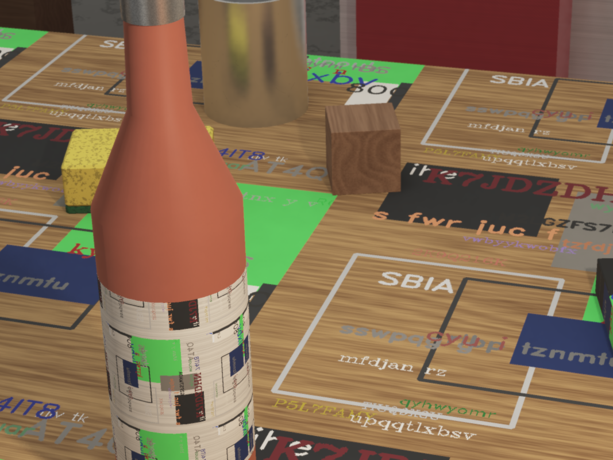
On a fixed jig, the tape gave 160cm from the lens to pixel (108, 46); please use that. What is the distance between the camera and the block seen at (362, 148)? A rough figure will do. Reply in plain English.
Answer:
Depth: 126cm.
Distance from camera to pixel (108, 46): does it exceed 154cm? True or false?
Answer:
true
